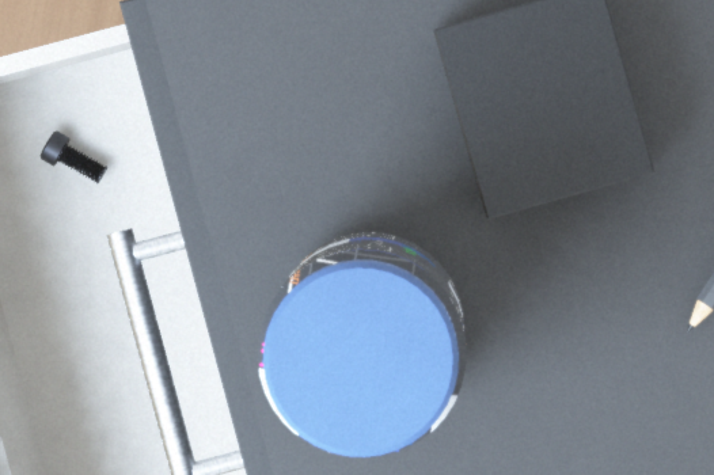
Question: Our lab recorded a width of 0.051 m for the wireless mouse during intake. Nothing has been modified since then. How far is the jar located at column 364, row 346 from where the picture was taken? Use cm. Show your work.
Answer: Physical span: about 7.1 cm
Edge pixels: (258, 358), (464, 332)
Apparent span = sqrt((464 - 258)^2 + (358 - 332)^2) = 208 px
Focal length: about 2770 px
Distance from the camera = focal length * physical span / apparent span = 2770 * 7.1 / 208 = 94.6 cm
